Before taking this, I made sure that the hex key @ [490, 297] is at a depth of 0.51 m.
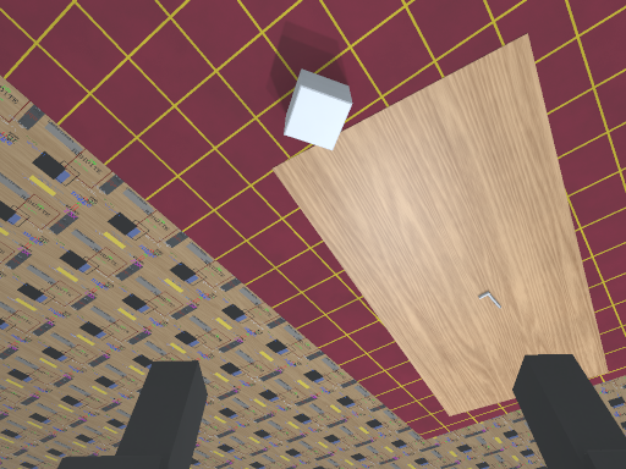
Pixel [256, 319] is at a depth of 1.537 m.
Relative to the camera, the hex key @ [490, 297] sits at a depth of 0.51 m.
